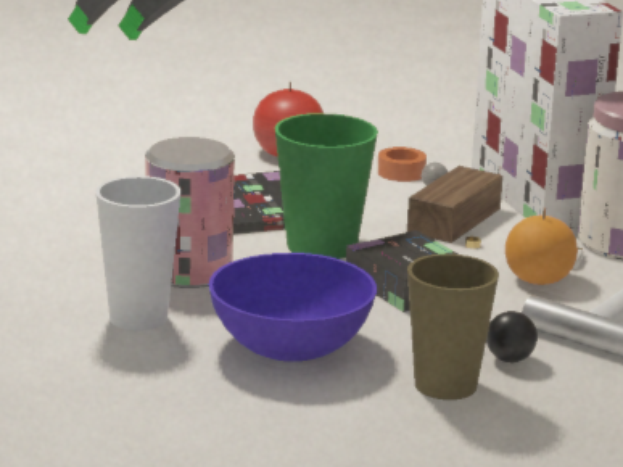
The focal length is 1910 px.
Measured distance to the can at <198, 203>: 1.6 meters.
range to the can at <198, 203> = 1.6 meters
